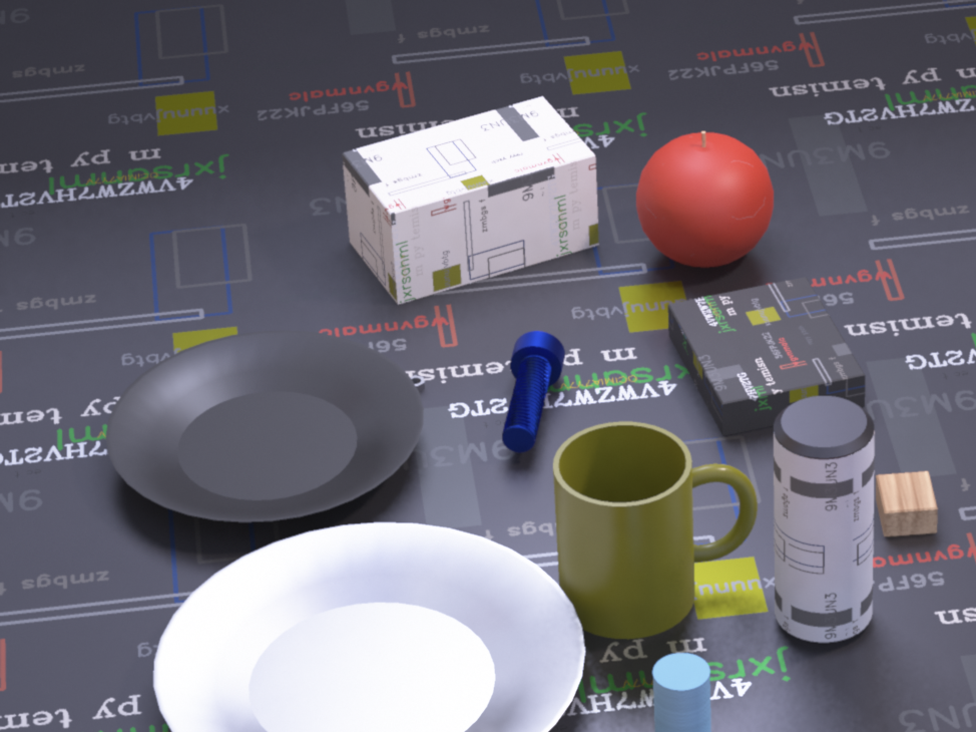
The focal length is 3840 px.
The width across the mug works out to 0.4 ft.
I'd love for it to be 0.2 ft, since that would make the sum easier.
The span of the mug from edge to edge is 0.4 ft.
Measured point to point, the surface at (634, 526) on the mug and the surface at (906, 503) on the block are 0.6 ft apart.
